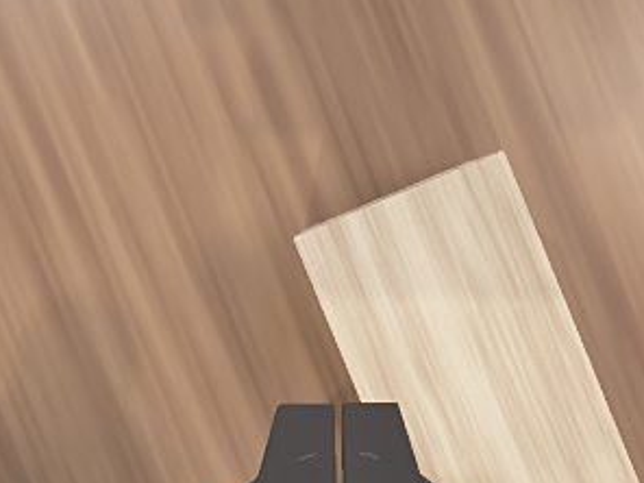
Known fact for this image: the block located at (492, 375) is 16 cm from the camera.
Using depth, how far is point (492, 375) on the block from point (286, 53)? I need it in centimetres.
about 9.8 cm
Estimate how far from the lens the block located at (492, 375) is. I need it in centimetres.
16 cm
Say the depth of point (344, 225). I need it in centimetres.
about 15.9 cm
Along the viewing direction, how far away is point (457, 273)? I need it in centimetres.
about 15.9 cm
